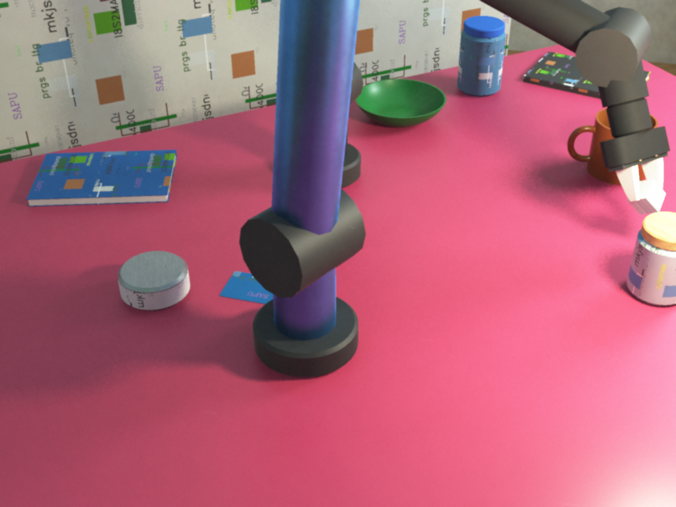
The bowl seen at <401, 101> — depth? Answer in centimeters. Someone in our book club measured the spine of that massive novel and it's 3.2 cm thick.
The range from the camera to the bowl seen at <401, 101> is 153.6 cm.
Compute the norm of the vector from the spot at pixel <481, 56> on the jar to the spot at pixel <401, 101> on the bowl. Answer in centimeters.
Straight-line distance, the spot at pixel <481, 56> on the jar to the spot at pixel <401, 101> on the bowl: 15.6 cm.
